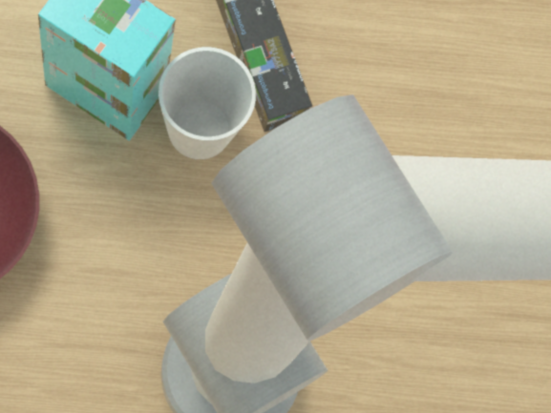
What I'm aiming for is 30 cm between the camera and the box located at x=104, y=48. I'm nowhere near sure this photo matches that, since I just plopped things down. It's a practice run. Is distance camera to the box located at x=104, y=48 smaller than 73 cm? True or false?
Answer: false
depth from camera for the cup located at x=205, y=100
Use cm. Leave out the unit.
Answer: 148
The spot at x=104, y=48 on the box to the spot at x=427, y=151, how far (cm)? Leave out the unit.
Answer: 34
